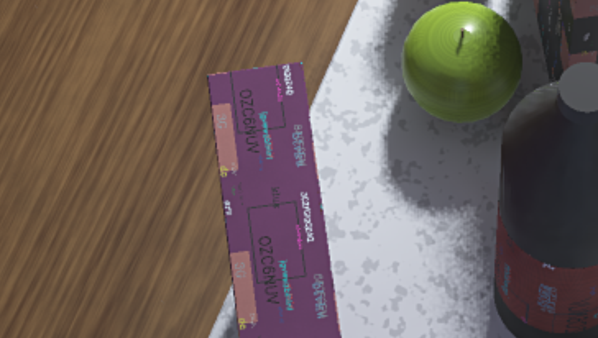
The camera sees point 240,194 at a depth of 45in.
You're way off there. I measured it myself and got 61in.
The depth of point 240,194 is 61in.
